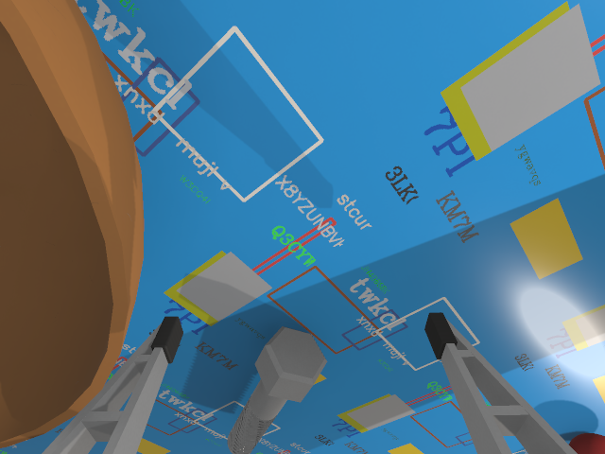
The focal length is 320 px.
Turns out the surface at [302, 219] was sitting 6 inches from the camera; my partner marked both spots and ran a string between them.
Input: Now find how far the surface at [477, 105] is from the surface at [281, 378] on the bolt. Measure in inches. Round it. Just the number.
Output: 6
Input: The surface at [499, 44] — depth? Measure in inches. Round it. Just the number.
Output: 4
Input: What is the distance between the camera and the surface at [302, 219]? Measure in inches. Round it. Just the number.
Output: 6
